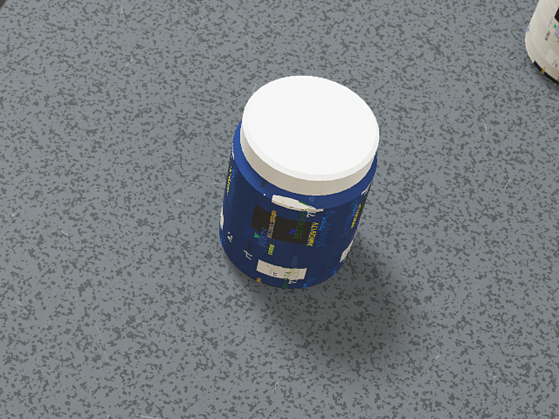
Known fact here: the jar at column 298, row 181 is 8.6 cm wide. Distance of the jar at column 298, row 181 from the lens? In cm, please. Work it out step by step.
Actual span = 8.6 cm (as stated)
Edges: (230, 160), (364, 204)
Apparent span = sqrt((364 - 230)**2 + (204 - 160)**2) = 141 px
Focal length ~ 1150 px
Depth = focal length * actual span / apparent span = 1150 * 8.6 / 141 = 70.1 cm
